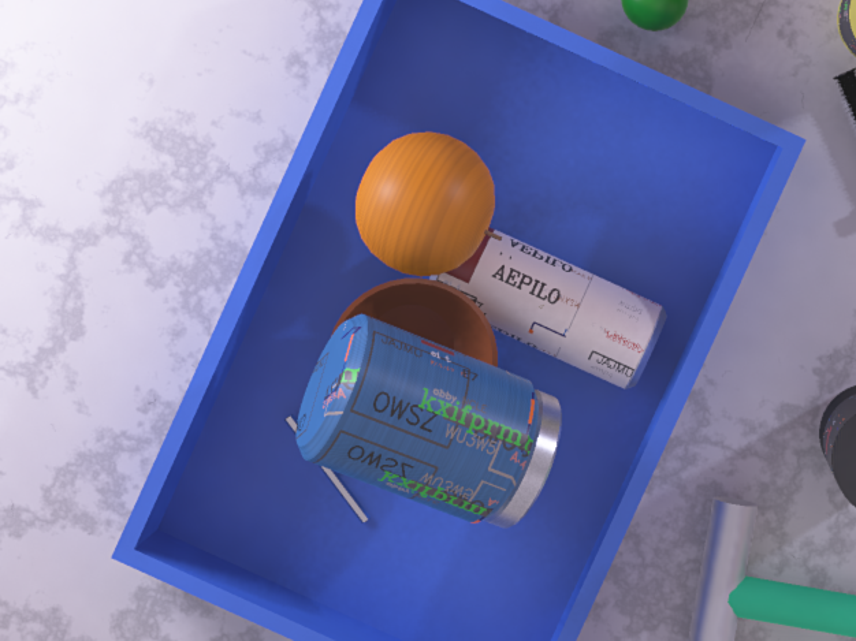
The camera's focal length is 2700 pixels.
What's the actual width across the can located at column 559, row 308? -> 0.05 m.
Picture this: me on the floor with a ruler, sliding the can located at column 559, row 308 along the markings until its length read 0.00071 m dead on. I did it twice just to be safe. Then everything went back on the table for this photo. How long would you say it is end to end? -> About 0.12 m, going by the photo. Is 0.00071 m a typo?
